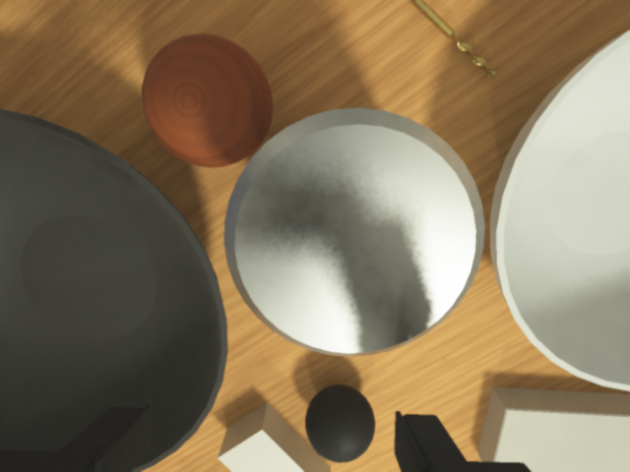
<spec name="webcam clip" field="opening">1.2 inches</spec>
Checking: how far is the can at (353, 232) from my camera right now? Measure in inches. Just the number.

4

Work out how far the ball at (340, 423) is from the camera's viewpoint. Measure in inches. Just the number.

8.2

